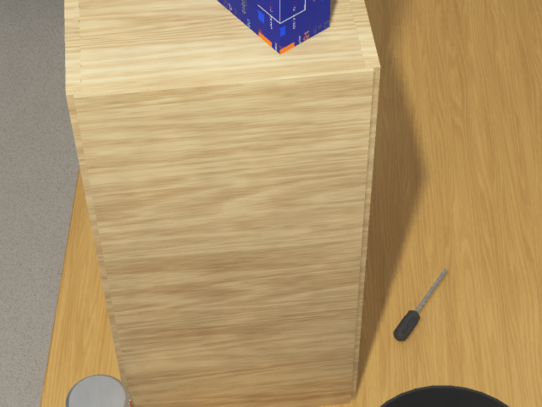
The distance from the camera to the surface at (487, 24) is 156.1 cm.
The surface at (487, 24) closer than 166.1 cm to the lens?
yes
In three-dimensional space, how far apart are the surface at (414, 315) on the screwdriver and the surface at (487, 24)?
46.4 cm
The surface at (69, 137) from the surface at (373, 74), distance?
I get 137.3 cm.
